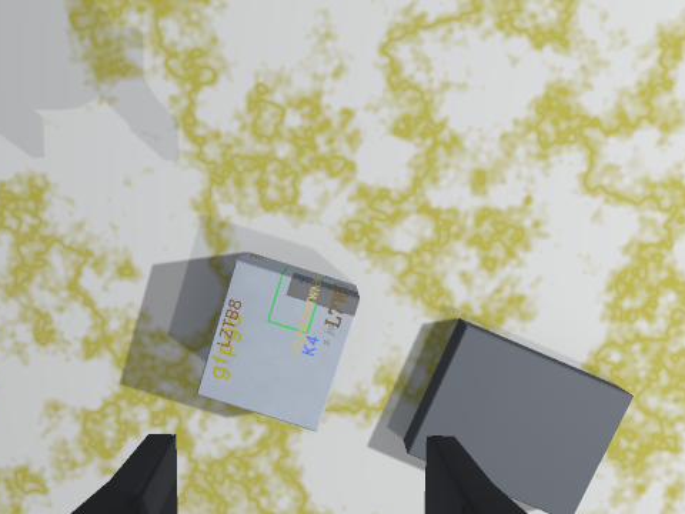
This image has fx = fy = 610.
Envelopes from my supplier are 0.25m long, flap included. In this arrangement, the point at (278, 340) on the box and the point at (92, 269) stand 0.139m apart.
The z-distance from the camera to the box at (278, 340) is 0.337m.
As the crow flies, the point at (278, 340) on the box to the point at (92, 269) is 0.139m.
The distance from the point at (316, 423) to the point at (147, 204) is 0.17m.
